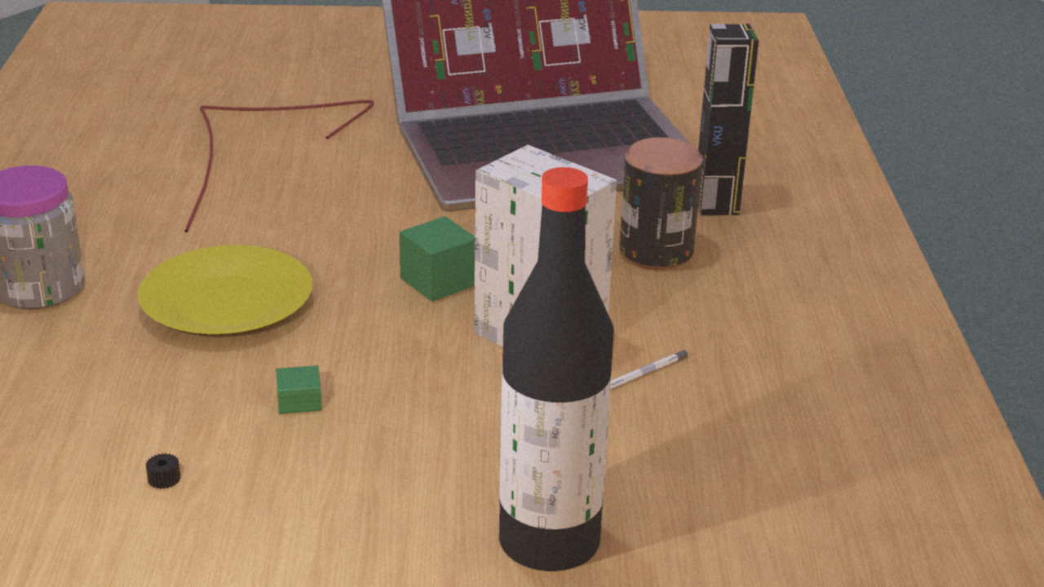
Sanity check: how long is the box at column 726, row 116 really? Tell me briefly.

0.2 metres or so.

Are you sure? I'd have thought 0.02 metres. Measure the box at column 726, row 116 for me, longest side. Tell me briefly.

I'd say 0.2 metres.

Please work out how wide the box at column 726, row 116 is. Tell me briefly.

0.05 metres or so.

